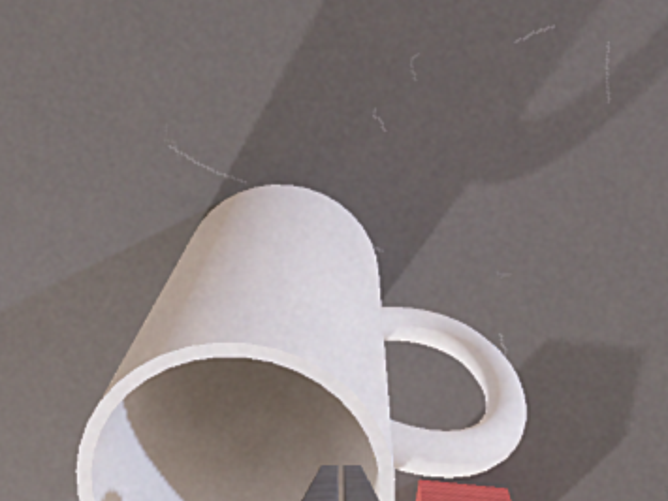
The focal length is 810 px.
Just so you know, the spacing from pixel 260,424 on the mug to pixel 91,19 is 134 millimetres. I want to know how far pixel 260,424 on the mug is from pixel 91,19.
134 millimetres.
